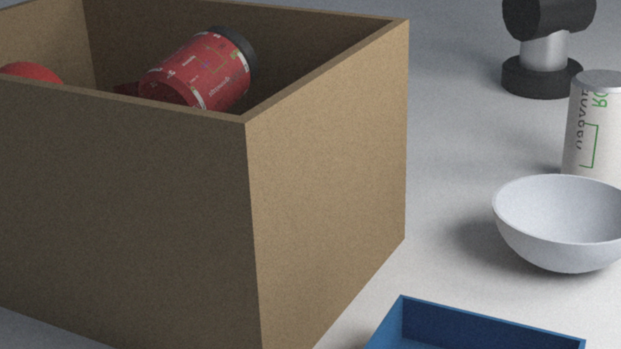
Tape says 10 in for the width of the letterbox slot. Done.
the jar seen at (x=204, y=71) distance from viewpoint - 26 in
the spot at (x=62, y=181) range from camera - 23 in
